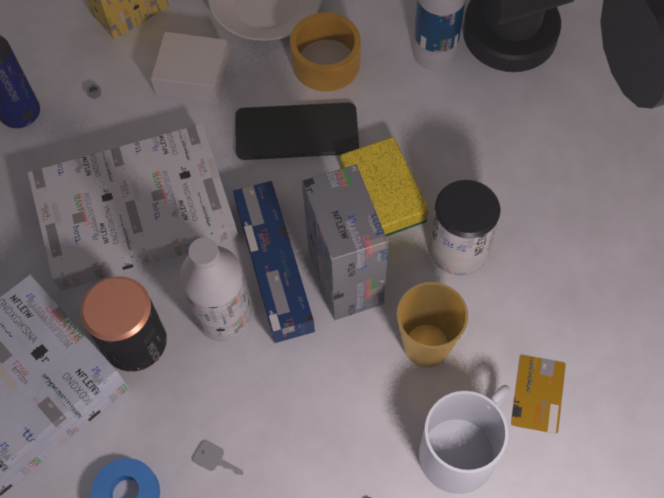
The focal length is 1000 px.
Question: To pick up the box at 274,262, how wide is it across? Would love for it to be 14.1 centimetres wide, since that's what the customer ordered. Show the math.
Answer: Depth ≈ 116.9 cm
Endpoints: (254, 266), (294, 255)
Apparent span = √((294 - 254)² + (266 - 255)²) = 41 px
Real span = depth × apparent span / focal length = 116.9 × 41 / 1000 = 4.8 cm
